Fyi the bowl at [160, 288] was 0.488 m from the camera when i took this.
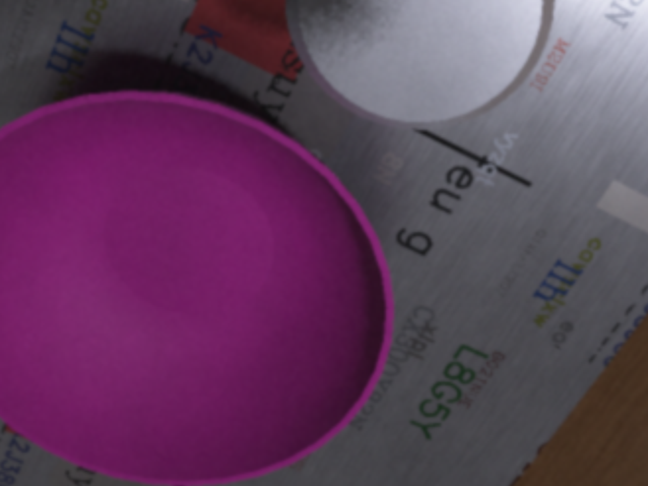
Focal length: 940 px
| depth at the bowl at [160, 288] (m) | 0.488 |
